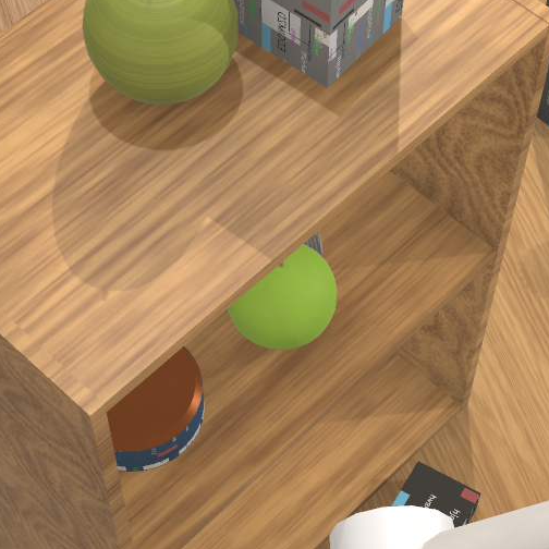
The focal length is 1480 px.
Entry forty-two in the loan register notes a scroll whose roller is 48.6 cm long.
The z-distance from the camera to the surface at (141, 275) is 71 cm.
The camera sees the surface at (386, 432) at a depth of 114 cm.
